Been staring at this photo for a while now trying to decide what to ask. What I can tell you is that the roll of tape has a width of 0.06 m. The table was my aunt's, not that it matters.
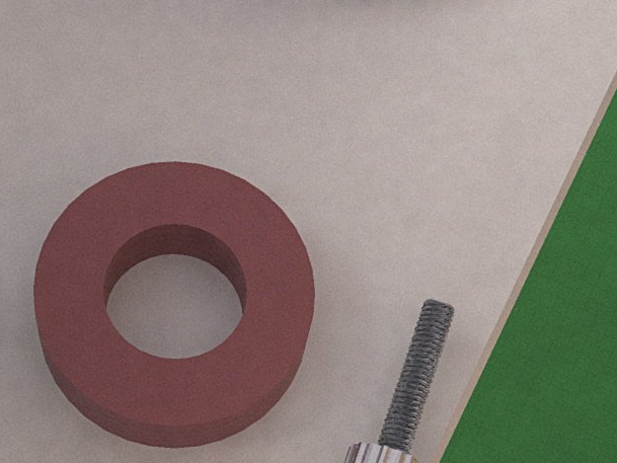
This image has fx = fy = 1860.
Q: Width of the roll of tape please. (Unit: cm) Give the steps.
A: Actual span ≈ 6.0 cm (your figure)
Answer: 6.0 cm
